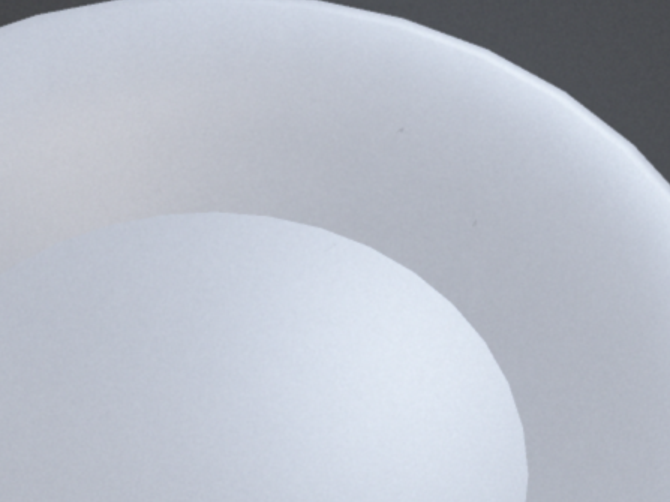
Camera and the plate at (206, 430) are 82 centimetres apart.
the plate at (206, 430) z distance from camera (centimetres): 82
